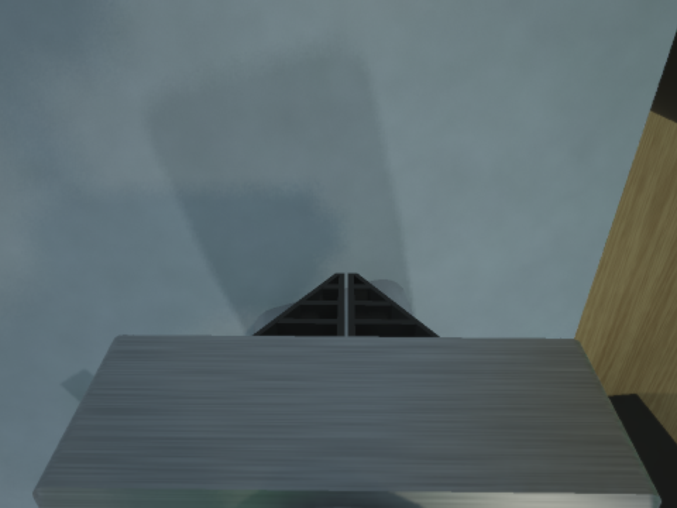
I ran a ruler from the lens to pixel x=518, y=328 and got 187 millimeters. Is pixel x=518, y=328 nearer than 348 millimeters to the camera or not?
Yes
